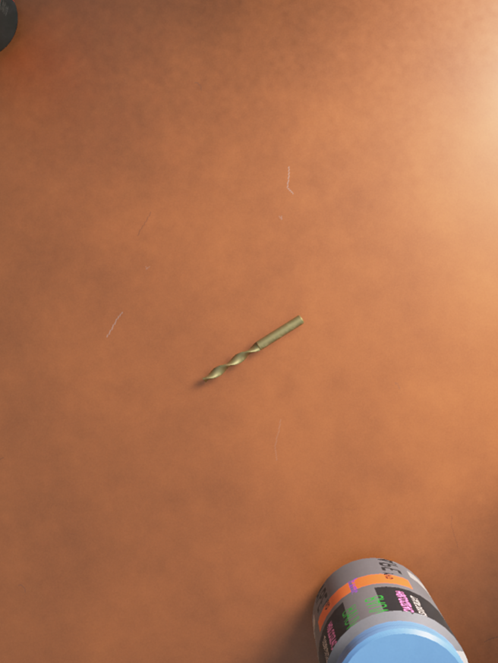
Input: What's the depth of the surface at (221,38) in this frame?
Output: ~57.9 cm
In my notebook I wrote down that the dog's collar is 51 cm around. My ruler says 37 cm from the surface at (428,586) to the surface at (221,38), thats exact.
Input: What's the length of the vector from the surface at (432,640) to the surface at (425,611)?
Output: ~2.9 cm
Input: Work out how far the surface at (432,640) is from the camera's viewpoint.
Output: ~43.3 cm
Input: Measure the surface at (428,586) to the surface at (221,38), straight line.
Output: 37 cm
